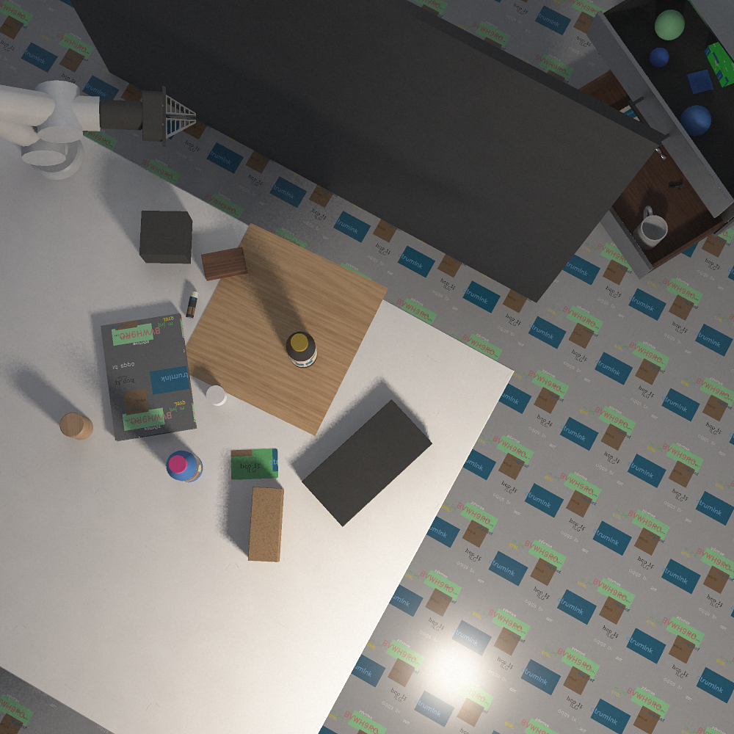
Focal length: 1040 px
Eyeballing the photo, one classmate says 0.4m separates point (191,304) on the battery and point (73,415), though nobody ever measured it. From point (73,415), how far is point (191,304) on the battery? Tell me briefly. Looks like 0.29m.
